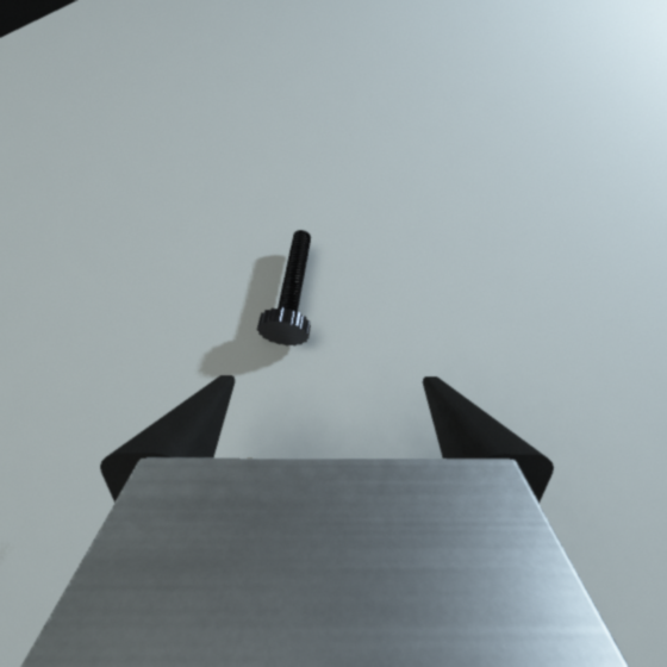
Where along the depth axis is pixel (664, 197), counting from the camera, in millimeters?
The camera is 358 mm from pixel (664, 197).
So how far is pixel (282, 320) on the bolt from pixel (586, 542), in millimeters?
I'd say 199 mm.
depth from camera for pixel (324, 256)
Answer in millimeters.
Roughly 247 mm.
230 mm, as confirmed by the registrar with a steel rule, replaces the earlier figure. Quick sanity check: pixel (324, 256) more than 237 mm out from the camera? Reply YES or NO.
NO
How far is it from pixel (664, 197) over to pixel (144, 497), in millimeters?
It comes to 457 mm.
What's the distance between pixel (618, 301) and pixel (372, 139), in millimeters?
Straight line: 220 mm.
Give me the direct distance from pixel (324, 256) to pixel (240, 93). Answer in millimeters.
167 mm
